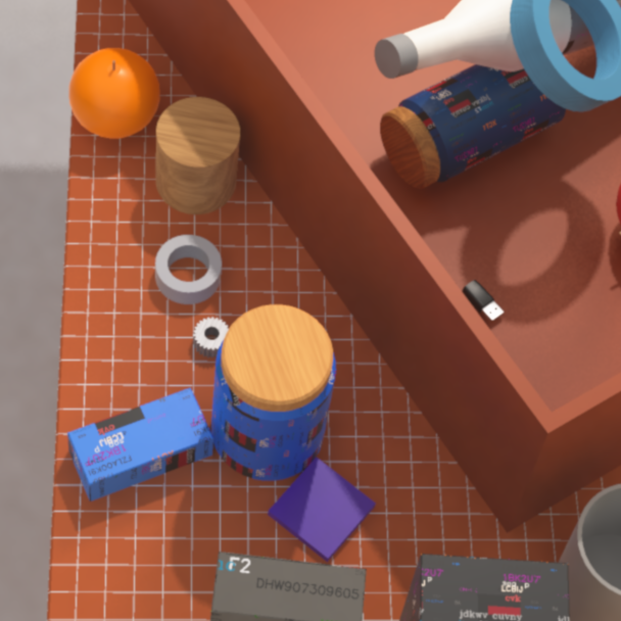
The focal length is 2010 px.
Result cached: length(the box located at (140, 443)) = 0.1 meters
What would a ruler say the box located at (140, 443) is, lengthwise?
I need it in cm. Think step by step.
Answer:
Physical size ≈ 10.0 cm, as given
Answer: 10.0 cm
